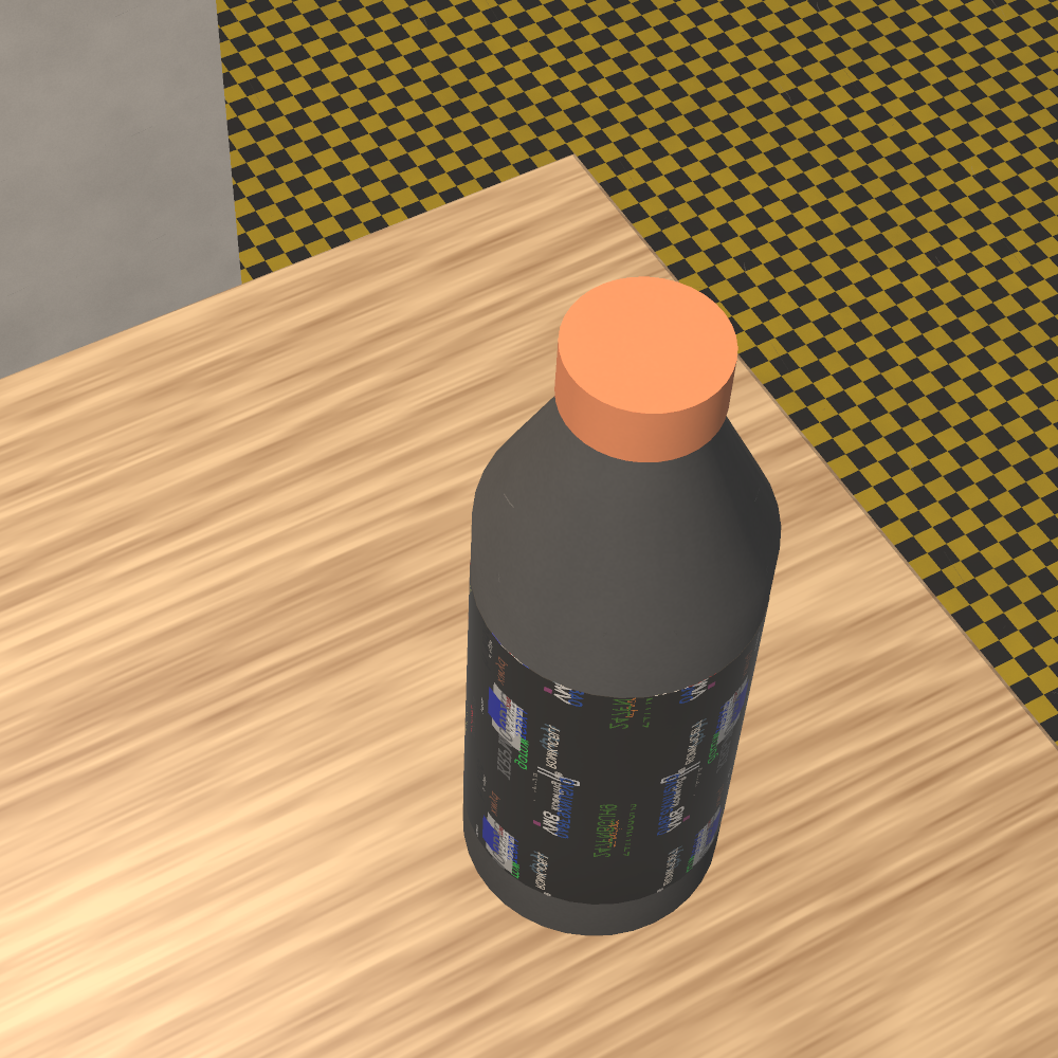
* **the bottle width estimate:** 55 millimeters
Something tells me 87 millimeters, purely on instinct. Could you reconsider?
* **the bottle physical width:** 55 millimeters
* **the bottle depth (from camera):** 408 millimeters
